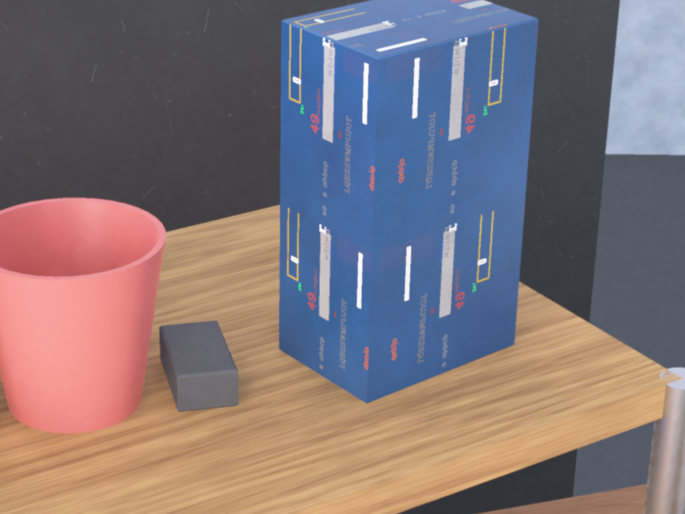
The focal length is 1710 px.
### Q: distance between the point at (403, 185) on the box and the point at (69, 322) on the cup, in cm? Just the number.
15

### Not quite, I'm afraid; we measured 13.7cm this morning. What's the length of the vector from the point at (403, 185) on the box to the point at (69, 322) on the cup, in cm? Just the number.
13.7

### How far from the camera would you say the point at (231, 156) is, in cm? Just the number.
120.8

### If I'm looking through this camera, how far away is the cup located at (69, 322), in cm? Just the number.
63.3

